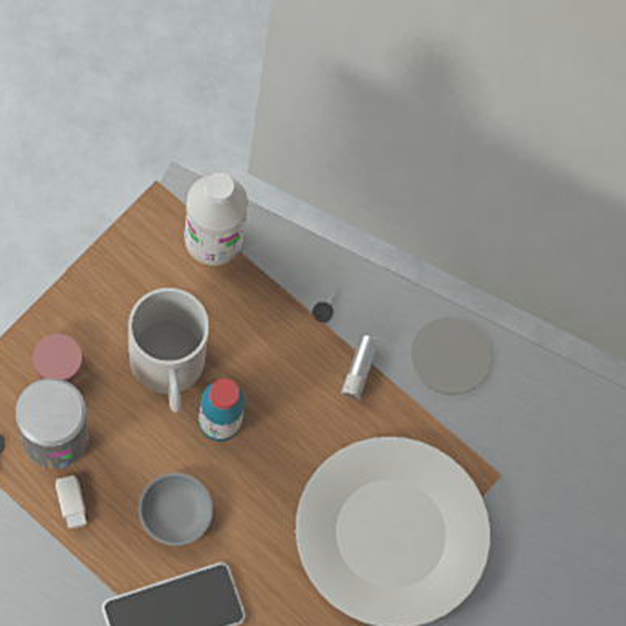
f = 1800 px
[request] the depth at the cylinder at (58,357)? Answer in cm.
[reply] 200
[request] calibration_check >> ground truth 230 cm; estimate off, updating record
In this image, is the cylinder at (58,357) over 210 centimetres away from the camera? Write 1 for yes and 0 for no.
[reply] 1
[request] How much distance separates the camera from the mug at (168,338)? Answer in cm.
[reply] 233
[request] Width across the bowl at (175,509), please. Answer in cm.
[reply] 9
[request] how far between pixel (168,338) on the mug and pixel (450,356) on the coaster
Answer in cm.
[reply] 37
